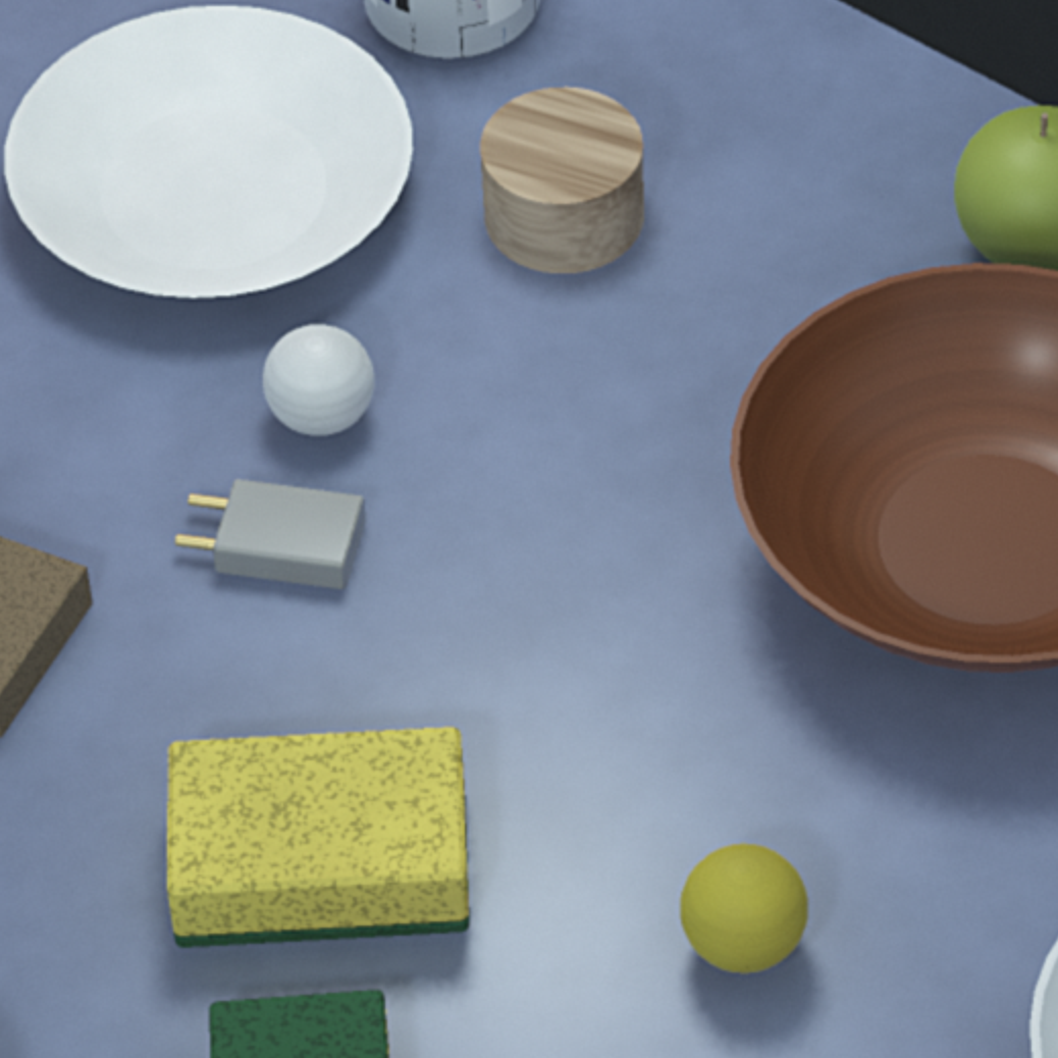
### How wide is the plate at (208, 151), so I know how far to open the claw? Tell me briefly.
My estimate is 15 cm.

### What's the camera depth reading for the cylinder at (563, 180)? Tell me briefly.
Somewhere near 188 cm.

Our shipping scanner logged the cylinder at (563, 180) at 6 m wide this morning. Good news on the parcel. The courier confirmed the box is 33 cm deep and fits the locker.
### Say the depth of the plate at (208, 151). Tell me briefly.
I'd estimate 193 cm.

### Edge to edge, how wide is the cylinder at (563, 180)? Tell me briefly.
That 6 m doesn't fit this picture. I'd estimate 6 cm.

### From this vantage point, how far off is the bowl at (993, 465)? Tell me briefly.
Close to 184 cm.

